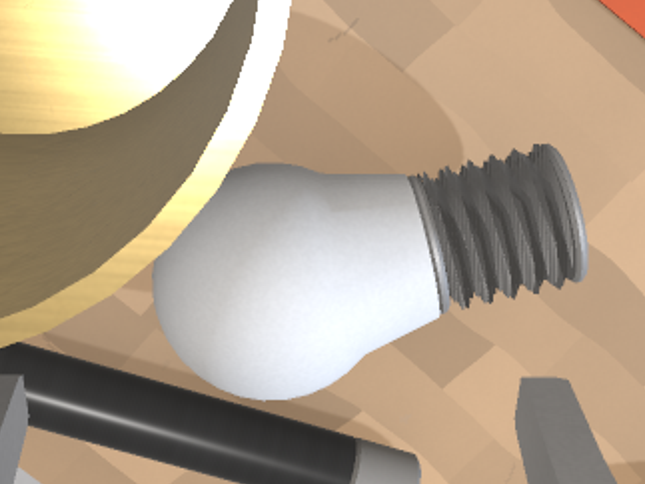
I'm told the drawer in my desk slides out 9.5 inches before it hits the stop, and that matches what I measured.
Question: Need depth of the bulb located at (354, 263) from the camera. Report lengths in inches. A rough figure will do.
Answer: I'd say 7 inches.

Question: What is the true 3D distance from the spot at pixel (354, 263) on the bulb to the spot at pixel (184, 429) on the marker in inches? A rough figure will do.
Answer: About 2 inches.

